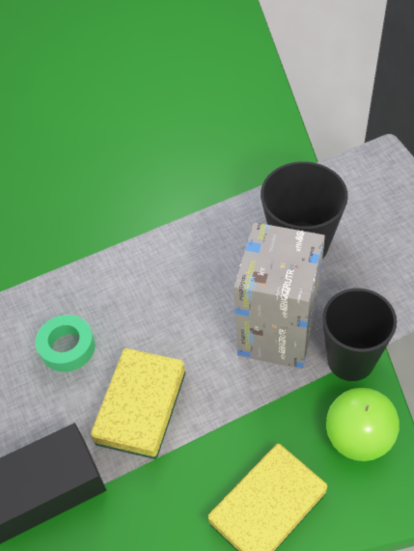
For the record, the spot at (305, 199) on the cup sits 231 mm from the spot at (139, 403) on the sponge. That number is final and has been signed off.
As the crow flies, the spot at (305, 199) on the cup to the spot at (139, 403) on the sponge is 231 mm.
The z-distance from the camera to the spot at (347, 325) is 589 mm.
